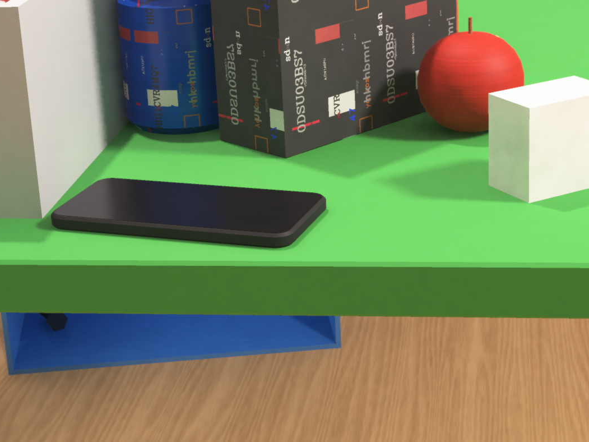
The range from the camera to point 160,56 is 940 millimeters.
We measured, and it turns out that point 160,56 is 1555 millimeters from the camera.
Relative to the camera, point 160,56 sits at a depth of 1555 millimeters.
